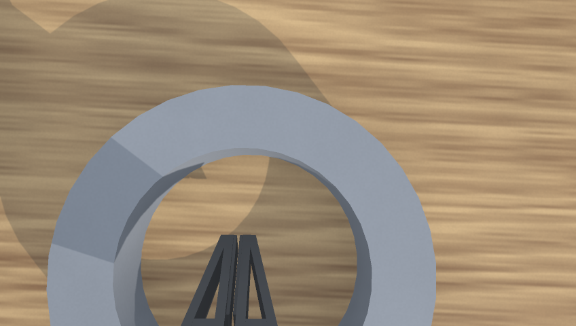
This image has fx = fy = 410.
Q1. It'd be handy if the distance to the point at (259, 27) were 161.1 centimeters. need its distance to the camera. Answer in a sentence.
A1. I'd estimate 15.1 centimeters.

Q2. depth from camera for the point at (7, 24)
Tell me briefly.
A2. 14.9 centimeters, roughly.

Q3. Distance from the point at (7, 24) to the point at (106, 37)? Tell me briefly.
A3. About 3.6 centimeters, straight-line.

